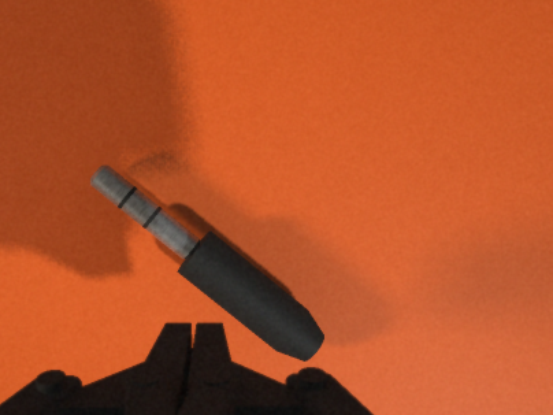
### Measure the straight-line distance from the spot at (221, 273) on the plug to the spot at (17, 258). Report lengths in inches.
2 inches

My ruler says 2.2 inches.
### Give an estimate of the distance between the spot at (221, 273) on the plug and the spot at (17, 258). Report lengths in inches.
2.2 inches

